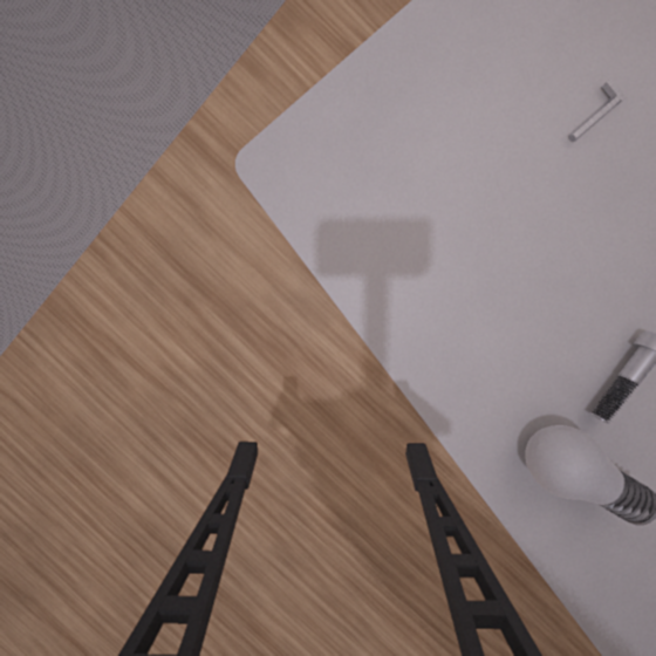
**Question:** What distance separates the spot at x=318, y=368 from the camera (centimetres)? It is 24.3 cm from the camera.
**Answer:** 24.3 cm

